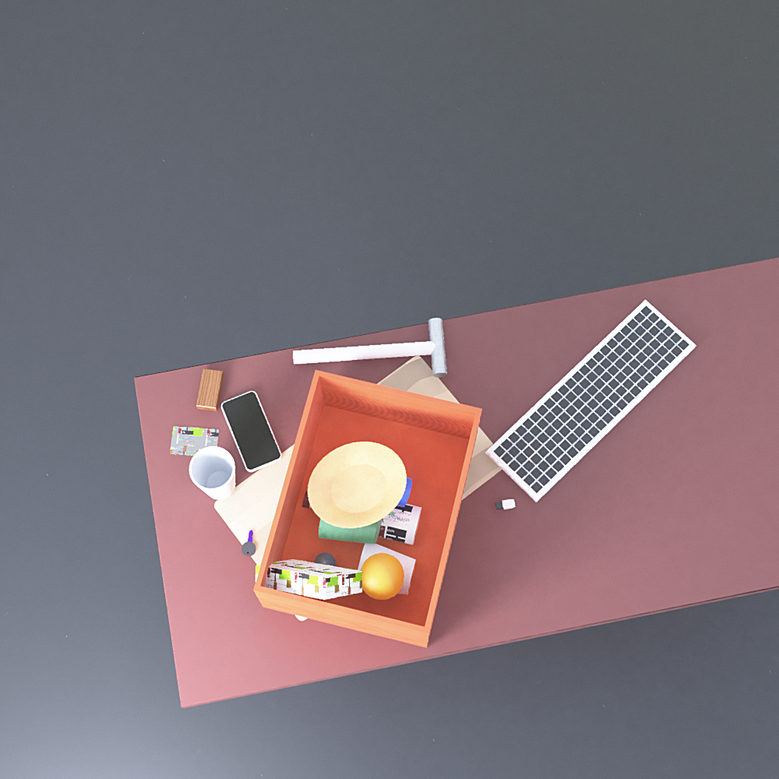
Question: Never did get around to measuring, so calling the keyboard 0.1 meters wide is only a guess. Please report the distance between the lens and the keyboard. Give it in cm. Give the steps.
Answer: True size ~ 12.7 cm
Opposite edges: (567, 375), (615, 424)
Size in pixels = sqrt((615 - 567)**2 + (424 - 375)**2) = 69 px
Focal length ~ 1330 px
Distance = focal length * true size / size in pixels = 1330 * 12.7 / 69 = 244.8 cm
